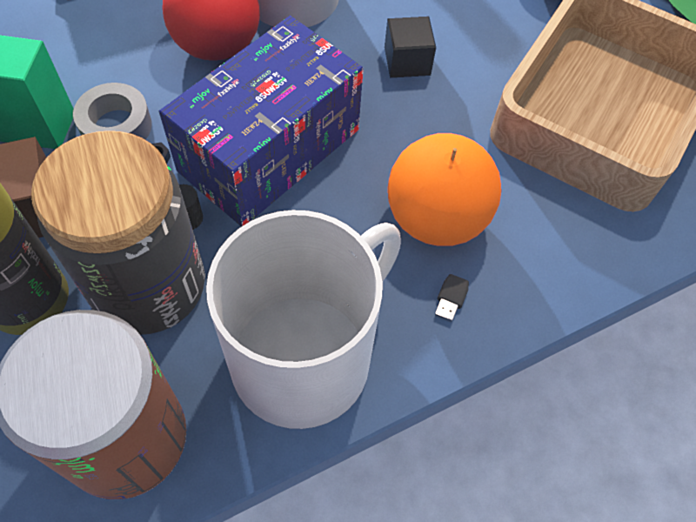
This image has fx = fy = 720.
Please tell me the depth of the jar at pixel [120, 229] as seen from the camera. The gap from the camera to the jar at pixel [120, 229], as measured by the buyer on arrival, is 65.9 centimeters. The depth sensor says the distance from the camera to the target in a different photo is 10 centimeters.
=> 65.9 centimeters.
